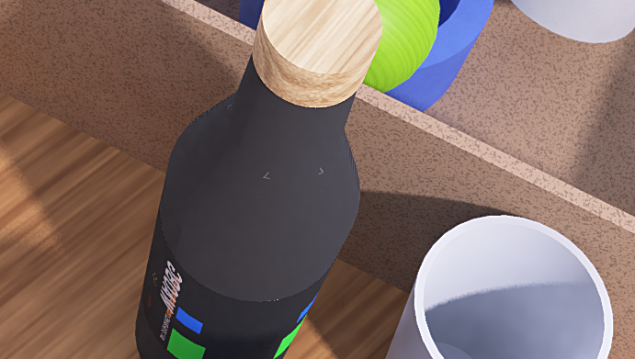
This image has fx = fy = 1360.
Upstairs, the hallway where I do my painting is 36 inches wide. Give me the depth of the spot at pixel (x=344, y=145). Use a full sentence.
Measured from the camera, the spot at pixel (x=344, y=145) is 15.2 inches away.
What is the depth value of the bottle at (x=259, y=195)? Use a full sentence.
The distance between the lens and the bottle at (x=259, y=195) is 14.9 inches.
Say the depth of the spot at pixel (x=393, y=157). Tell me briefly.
The spot at pixel (x=393, y=157) sits 18.8 inches from the camera.
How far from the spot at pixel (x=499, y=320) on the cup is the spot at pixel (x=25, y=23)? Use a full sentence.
In the real scene, the spot at pixel (x=499, y=320) on the cup and the spot at pixel (x=25, y=23) are separated by 8.4 inches, point to point.
